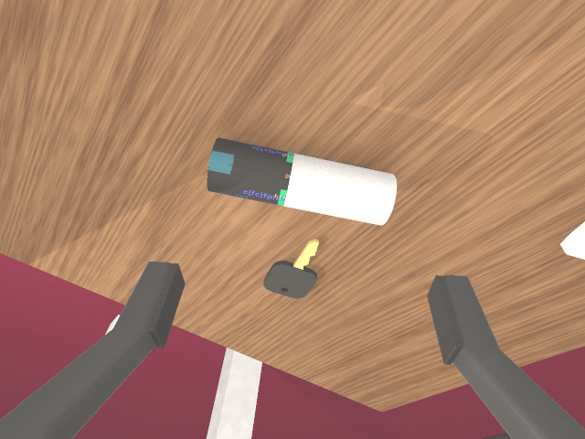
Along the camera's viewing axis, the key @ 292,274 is 0.197 metres out.
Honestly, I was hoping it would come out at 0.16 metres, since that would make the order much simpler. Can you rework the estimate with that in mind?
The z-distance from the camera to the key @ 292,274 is 0.197 metres.
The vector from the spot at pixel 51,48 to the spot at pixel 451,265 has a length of 0.192 metres.
